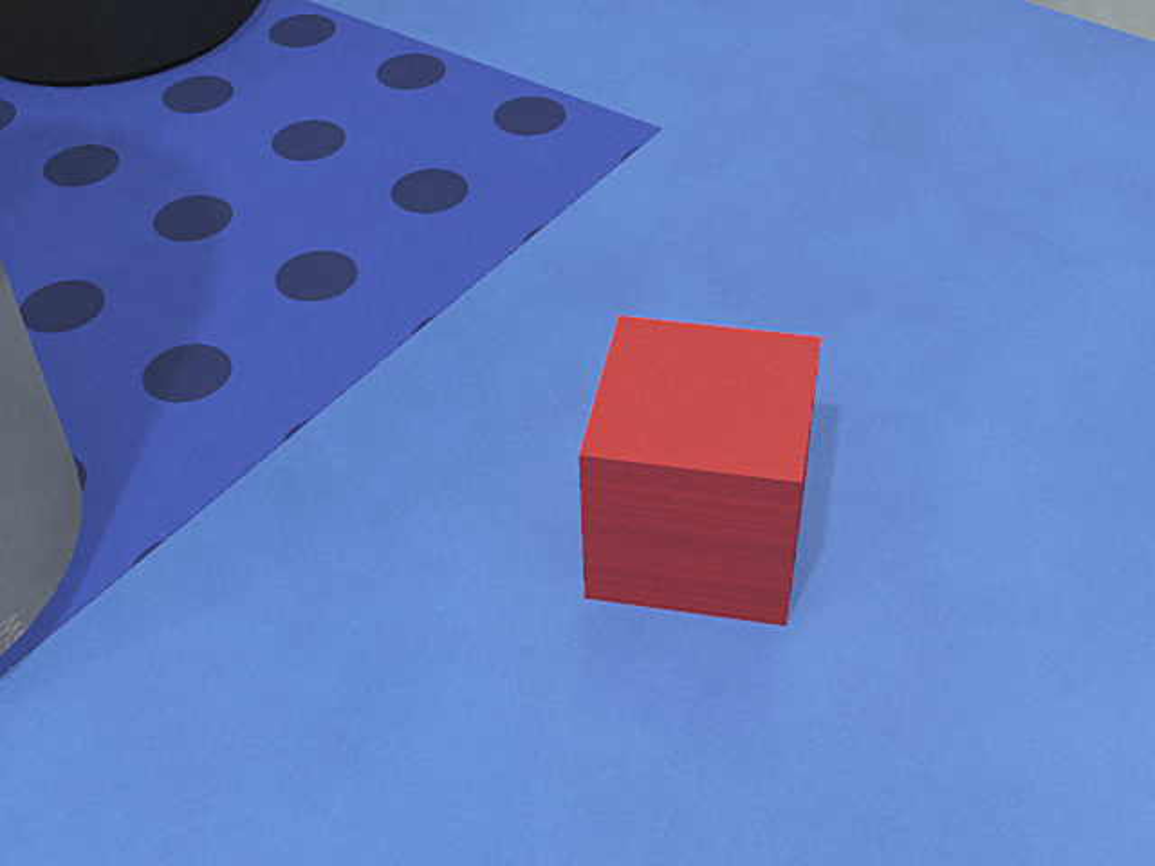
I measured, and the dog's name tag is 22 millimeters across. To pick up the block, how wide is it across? 31 millimeters
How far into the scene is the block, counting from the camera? 210 millimeters
